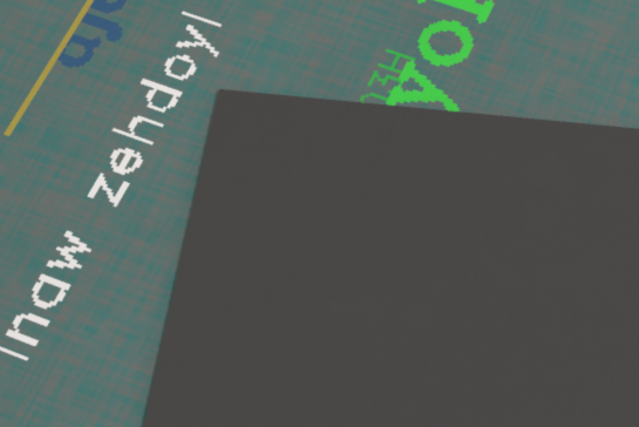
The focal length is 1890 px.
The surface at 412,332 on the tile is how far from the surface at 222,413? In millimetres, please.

about 40 millimeters

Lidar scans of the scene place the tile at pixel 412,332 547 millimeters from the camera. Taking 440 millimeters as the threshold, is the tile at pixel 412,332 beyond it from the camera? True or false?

true

